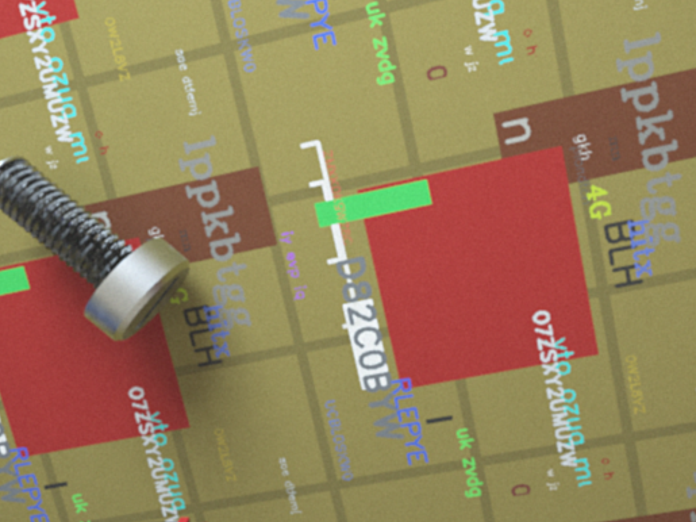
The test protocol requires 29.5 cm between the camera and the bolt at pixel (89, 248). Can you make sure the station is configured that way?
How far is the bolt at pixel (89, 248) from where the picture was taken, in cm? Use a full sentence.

The camera depth at the bolt at pixel (89, 248) is 22 cm.

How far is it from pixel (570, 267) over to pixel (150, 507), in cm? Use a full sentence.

A string stretched from pixel (570, 267) to pixel (150, 507) would measure 19.9 cm.

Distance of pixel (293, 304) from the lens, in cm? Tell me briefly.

The camera is separated from pixel (293, 304) by 24.1 cm.

